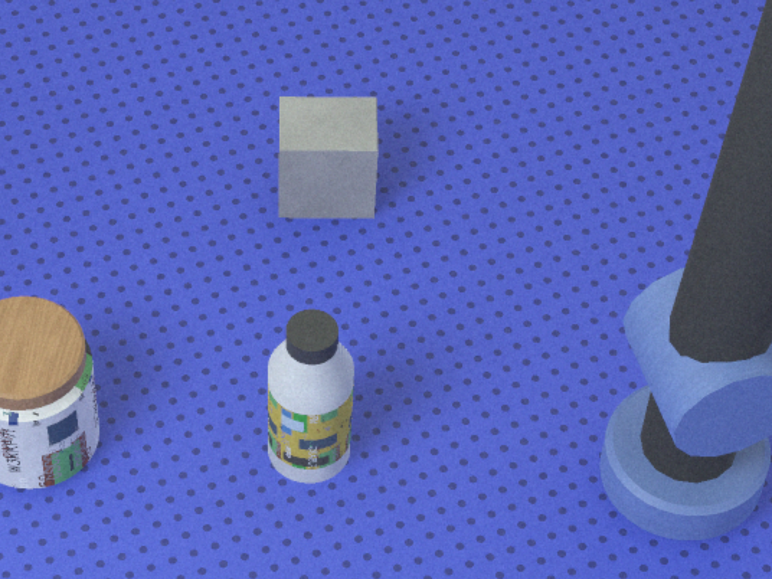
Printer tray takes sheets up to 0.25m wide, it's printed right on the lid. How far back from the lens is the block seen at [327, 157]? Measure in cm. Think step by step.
Real size ≈ 6.1 cm
Opposite edges: (280, 156), (377, 158)
Size in pixels = √((377 - 280)² + (158 - 156)²) = 97 px
Focal length ≈ 2370 px
Depth = focal length · real size / size in pixels = 2370 · 6.1 / 97 = 149.0 cm
